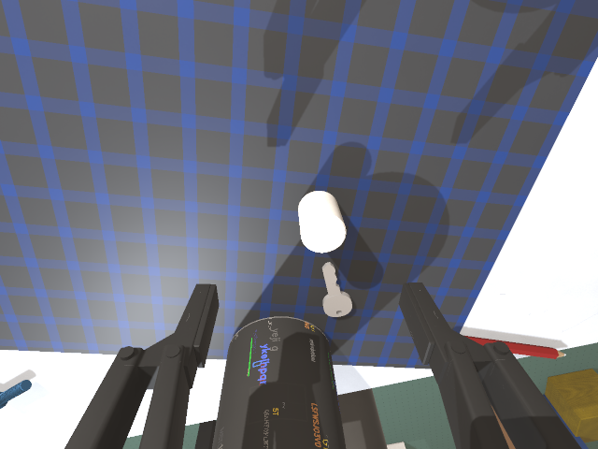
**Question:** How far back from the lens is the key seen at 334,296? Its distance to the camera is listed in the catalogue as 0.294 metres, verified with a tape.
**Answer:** 0.294 metres

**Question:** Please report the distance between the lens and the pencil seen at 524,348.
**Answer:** 0.334 metres

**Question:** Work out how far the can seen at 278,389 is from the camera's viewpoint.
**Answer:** 0.24 metres

